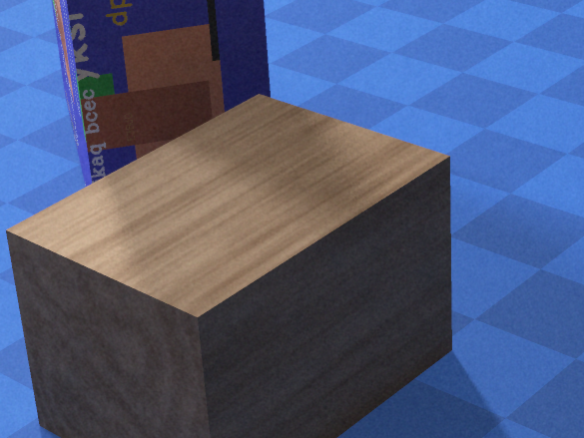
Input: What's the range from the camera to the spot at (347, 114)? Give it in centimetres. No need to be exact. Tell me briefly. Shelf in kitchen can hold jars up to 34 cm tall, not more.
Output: Maybe 39 cm.
